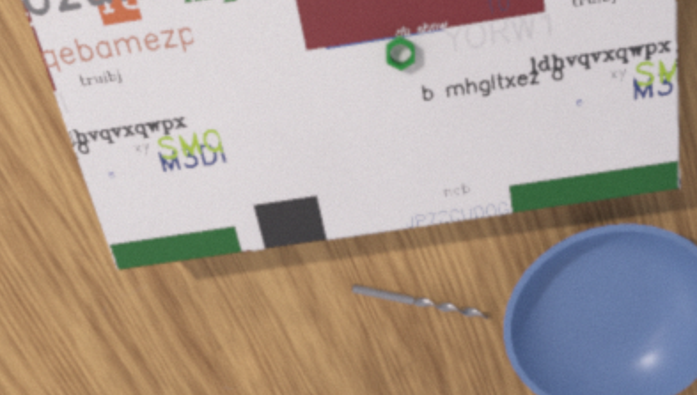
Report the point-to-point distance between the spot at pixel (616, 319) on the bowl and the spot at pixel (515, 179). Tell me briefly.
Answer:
My estimate is 10.4 cm.
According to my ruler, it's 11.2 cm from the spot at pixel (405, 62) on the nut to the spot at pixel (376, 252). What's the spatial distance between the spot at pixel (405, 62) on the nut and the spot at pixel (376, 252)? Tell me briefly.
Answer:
It comes to 11.2 cm.
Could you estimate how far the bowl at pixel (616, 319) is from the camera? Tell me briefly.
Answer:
38.2 cm.
